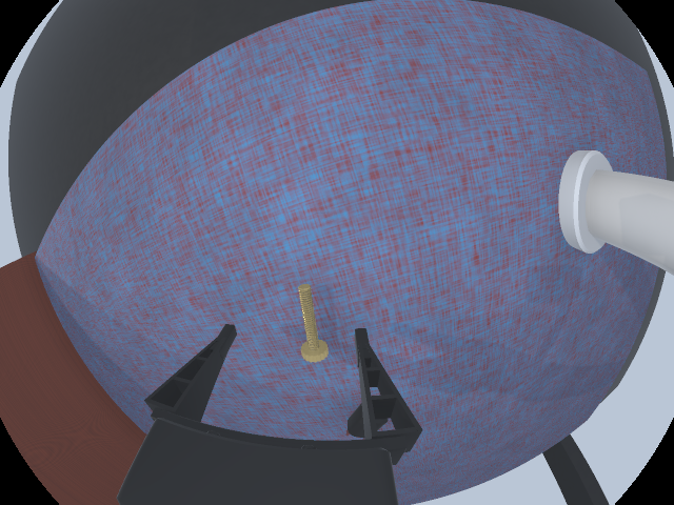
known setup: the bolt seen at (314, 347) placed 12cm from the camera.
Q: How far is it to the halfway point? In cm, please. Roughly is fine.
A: 6cm
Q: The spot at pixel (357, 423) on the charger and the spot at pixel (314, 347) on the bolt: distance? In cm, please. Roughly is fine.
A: 8cm
